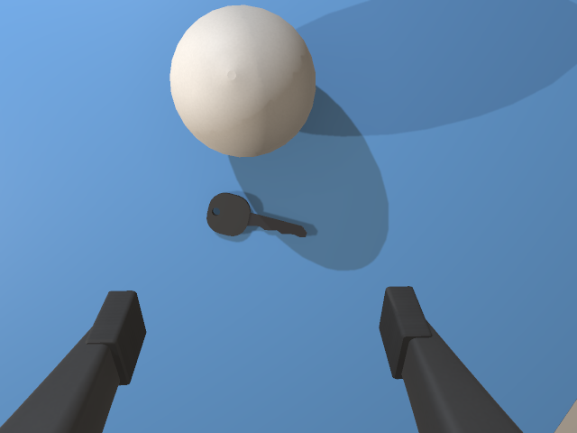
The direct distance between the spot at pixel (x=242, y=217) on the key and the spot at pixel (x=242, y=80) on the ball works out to 0.079 m.
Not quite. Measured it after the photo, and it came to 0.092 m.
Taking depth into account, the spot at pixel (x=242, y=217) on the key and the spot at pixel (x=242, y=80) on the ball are 0.092 m apart.
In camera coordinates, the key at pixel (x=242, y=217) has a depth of 0.239 m.
